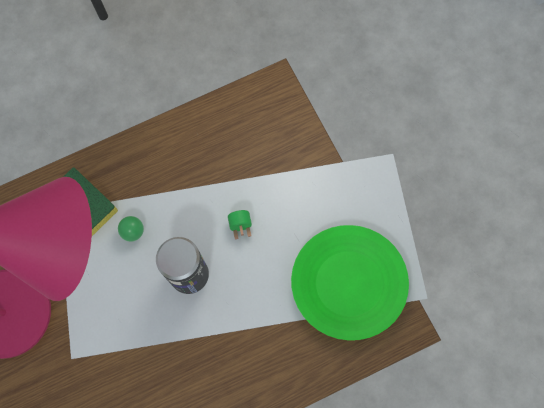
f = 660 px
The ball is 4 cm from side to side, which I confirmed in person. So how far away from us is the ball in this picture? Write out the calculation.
True size = 4.0 cm, as given
Opposite edges: (118, 228), (143, 228)
Size in pixels = 143 - 118 = 25 px
Depth = focal length × true size / size in pixels = 660 × 4.0 / 25 = 105.6 cm
